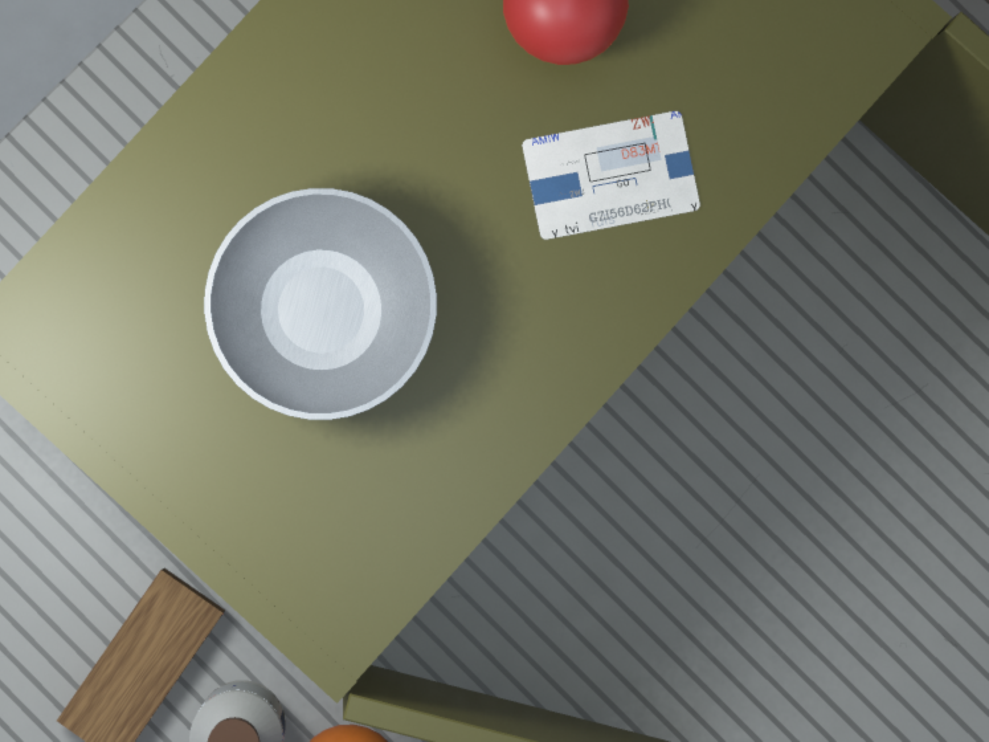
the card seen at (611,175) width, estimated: 0.2 ft.
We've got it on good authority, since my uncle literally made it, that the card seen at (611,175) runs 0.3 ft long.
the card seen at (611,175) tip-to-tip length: 0.3 ft.
